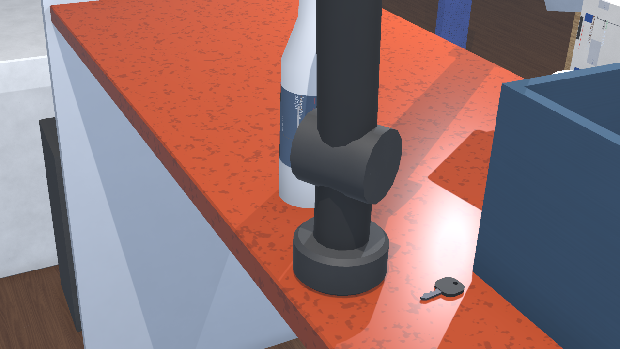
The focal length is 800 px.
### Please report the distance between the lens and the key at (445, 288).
~64.6 centimetres.

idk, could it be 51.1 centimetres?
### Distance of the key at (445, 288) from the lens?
~64.6 centimetres.

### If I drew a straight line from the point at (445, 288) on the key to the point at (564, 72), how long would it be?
~19.5 centimetres.

